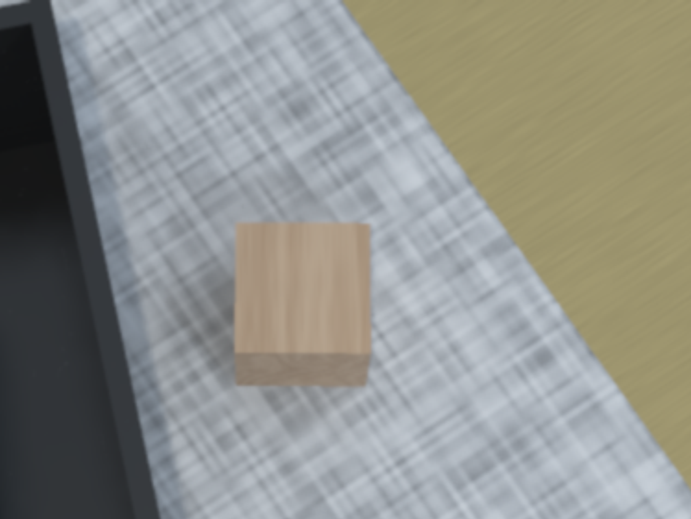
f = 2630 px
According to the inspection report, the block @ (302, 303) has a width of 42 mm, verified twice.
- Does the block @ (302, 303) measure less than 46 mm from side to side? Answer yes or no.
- yes
